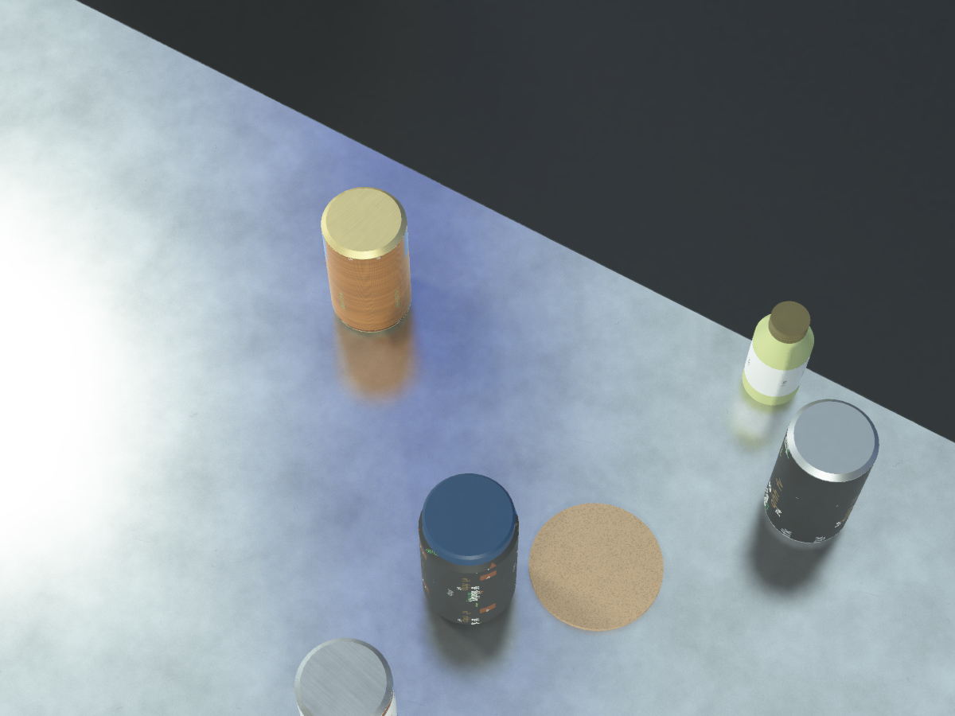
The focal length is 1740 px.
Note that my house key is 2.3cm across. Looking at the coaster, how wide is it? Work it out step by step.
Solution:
Distance from the camera ~ 132.6 cm
Opposite edges: (528, 566), (663, 566)
Size in the image = 663 - 528 = 135 px
Real size = distance from the camera * size in the image / focal length = 132.6 * 135 / 1740 = 10.3 cm
